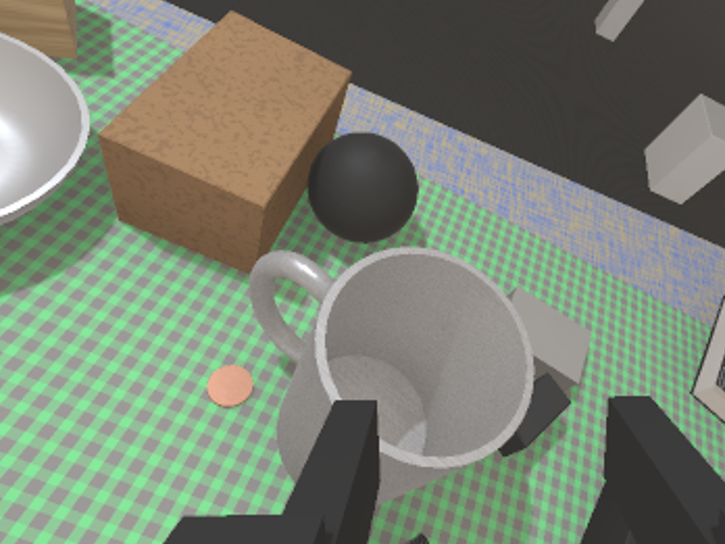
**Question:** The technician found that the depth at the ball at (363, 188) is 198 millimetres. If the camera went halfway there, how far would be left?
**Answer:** 99 millimetres

